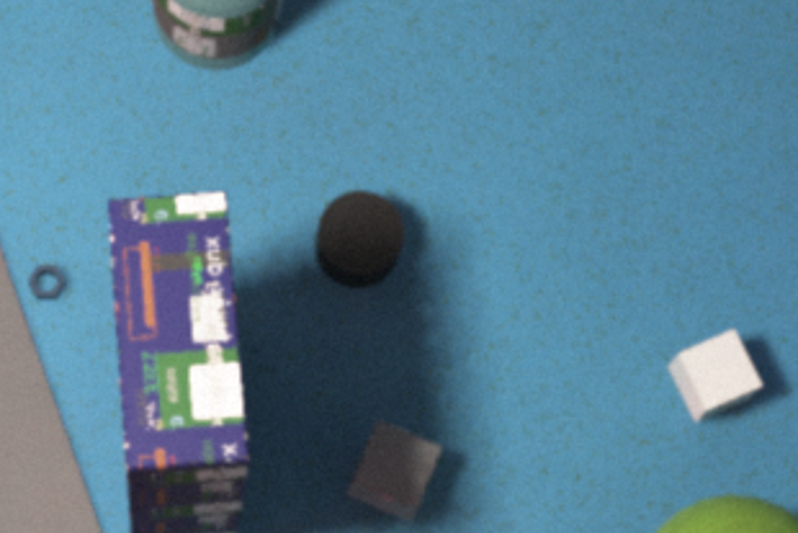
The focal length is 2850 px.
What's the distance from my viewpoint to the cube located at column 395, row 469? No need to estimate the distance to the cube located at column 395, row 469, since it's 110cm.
110cm

